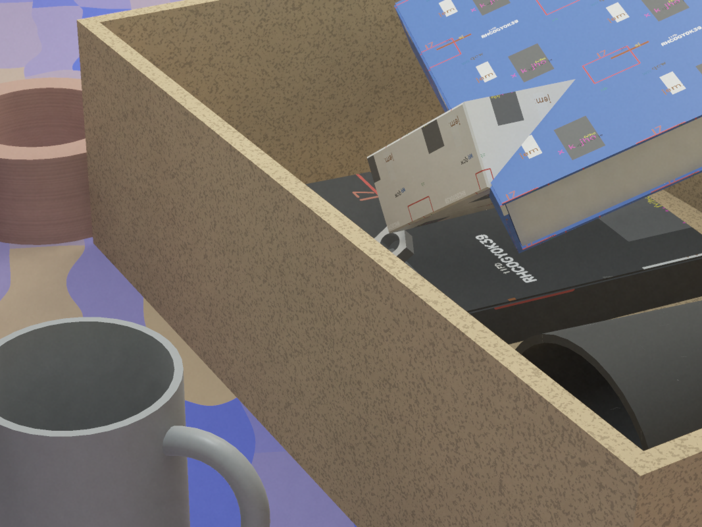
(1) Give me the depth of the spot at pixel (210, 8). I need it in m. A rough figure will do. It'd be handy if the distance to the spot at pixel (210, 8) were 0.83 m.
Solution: 0.73
